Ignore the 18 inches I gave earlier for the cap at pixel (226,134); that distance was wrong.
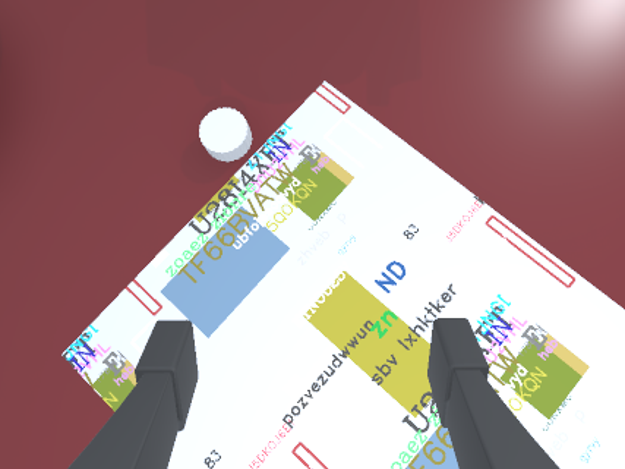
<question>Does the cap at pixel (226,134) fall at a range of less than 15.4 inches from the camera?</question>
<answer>yes</answer>
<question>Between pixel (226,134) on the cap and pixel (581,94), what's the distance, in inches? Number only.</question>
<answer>7.9</answer>
